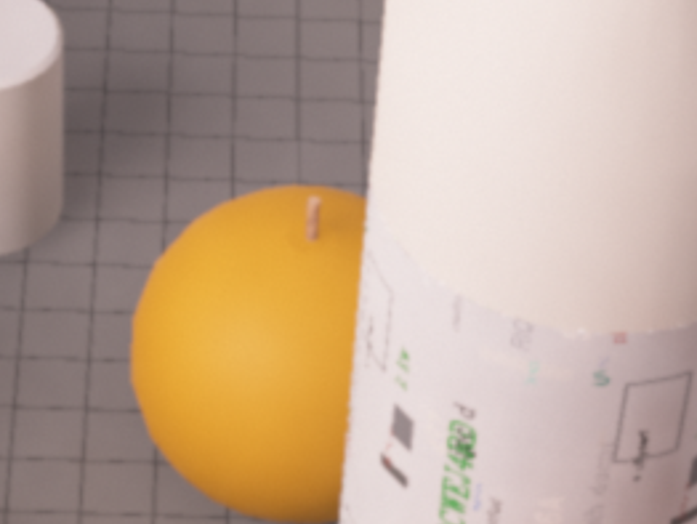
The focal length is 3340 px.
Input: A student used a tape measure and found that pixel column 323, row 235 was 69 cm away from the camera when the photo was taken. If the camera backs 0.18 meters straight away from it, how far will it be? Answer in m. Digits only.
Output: 0.87
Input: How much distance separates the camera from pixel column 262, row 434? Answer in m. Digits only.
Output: 0.68
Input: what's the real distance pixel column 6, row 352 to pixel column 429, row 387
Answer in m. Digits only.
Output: 0.2
